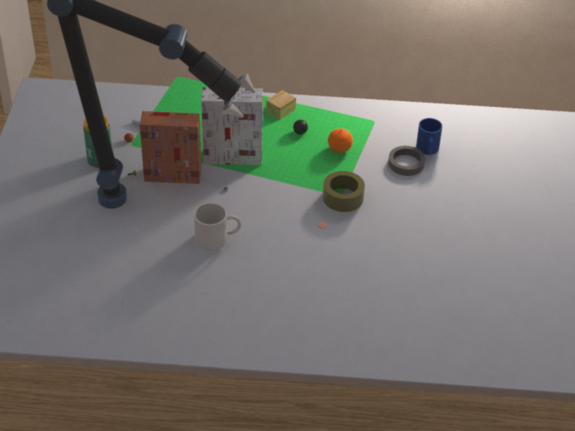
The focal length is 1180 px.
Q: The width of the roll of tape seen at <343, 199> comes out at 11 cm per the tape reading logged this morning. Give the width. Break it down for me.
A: Actual span = 11.0 cm (your figure)
Answer: 11.0 cm
